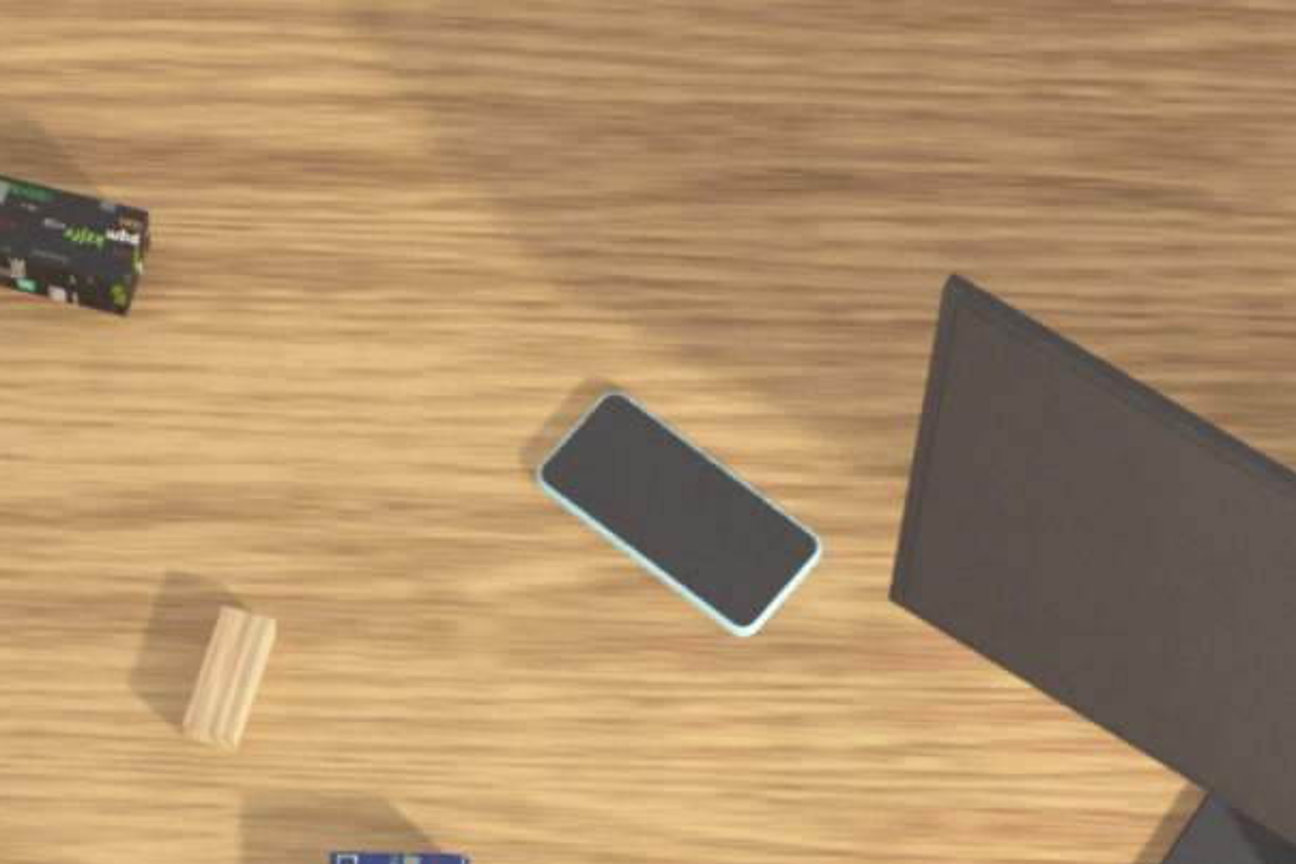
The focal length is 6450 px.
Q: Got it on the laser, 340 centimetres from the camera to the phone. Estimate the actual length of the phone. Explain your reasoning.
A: Distance from the camera ≈ 340.0 cm (as stated)
Edge pixels: (570, 432), (787, 594)
Span in pixels = √((787 - 570)² + (594 - 432)²) = 271 px
Actual span = distance from the camera × span in pixels / focal length = 340.0 × 271 / 6450 = 14.3 cm
